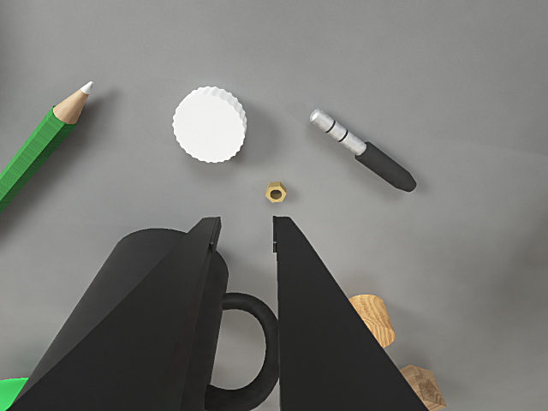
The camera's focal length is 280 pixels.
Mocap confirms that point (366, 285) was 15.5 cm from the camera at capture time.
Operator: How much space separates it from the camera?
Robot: 15.5 cm
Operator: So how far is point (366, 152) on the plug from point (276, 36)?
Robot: 4.9 cm
